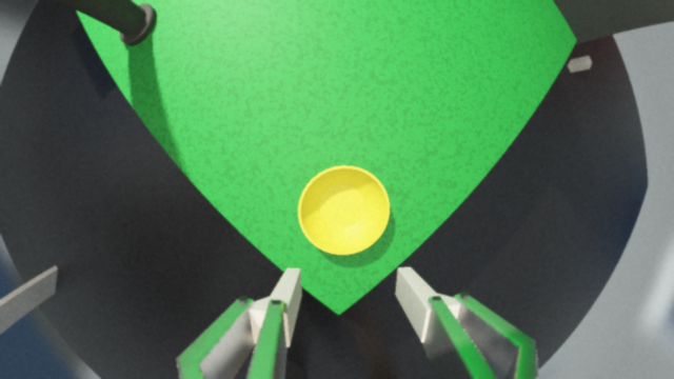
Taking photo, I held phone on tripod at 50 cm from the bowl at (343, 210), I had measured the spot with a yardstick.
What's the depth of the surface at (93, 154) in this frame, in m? 1.488
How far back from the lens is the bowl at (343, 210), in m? 0.5
